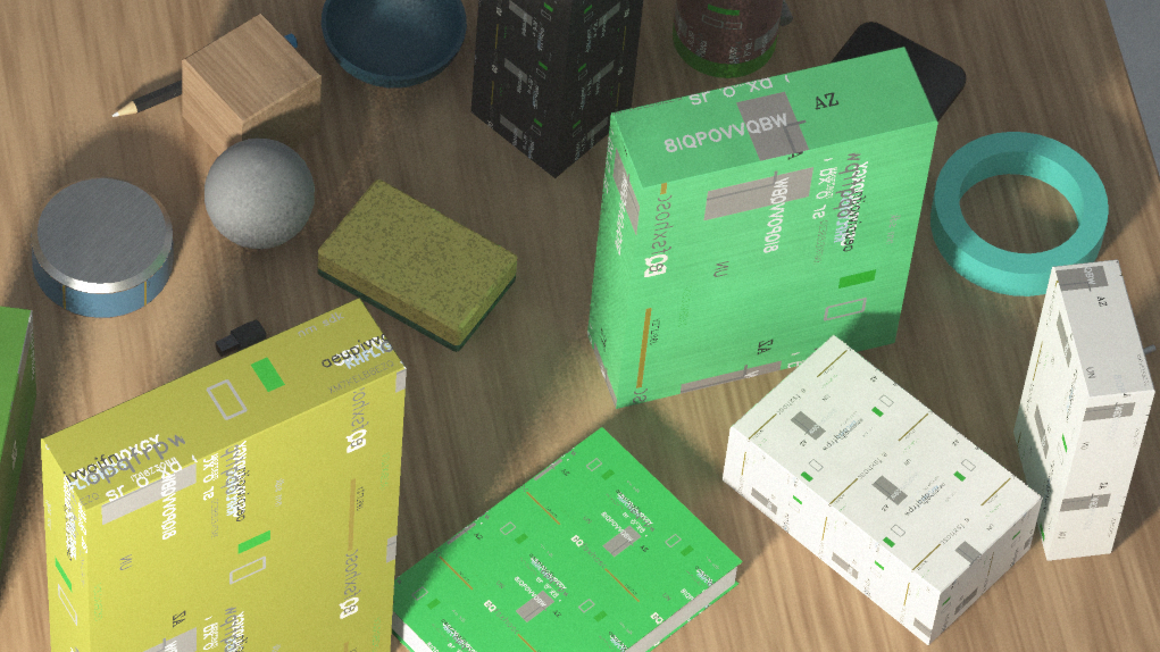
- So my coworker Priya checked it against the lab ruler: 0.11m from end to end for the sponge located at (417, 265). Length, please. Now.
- 0.11m
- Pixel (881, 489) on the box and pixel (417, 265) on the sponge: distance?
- approx. 0.33m
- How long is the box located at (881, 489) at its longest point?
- approx. 0.18m
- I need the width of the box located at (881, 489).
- approx. 0.11m
